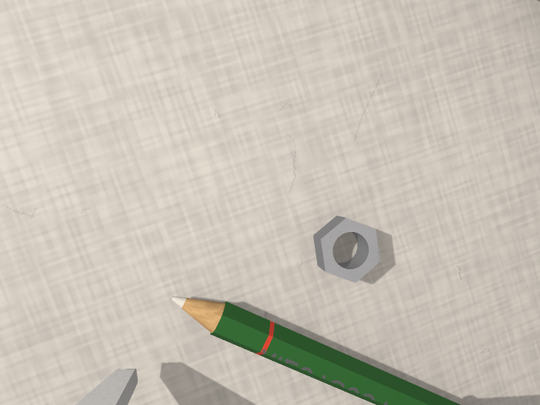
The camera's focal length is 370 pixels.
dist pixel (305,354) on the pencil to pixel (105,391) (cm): 5.1
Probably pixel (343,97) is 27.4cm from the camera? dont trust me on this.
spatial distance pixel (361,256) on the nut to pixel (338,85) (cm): 5
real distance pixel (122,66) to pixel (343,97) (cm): 6.3
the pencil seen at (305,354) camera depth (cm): 10.1
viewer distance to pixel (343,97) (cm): 10.9
